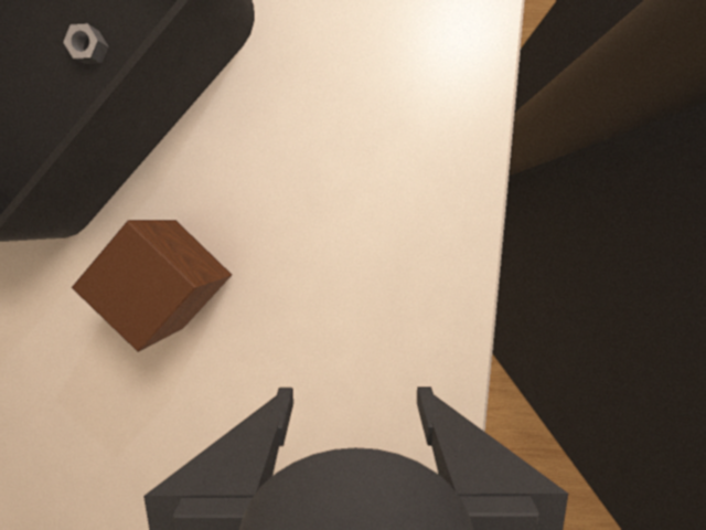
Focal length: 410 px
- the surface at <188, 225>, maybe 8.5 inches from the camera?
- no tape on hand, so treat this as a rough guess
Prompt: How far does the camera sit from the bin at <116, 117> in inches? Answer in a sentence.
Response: Relative to the camera, the bin at <116, 117> sits at a depth of 8.6 inches.

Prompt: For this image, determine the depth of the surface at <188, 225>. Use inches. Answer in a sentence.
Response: The surface at <188, 225> has a depth from the camera of 10.7 inches.

